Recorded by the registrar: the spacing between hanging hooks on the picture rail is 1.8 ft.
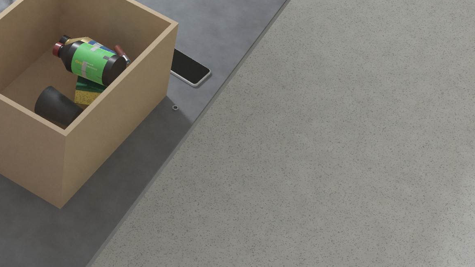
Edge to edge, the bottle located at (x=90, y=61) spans 0.2 ft.
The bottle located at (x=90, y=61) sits 7 ft from the camera.
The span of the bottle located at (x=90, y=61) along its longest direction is 0.5 ft.
